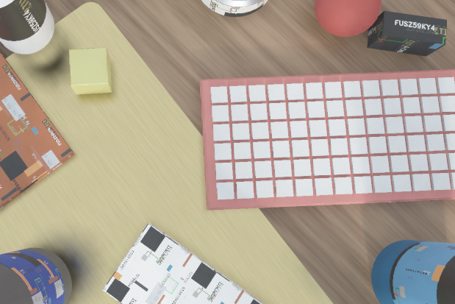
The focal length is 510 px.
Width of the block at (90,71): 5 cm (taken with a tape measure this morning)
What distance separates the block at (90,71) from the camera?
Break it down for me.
Actual size: about 5.0 cm (as stated)
Opposite edges: (70, 72), (110, 69)
Size in pixels = sqrt((110 - 70)^2 + (72 - 69)^2) = 40 px
Distance = focal length * actual size / size in pixels = 510 * 5.0 / 40 = 63.8 cm
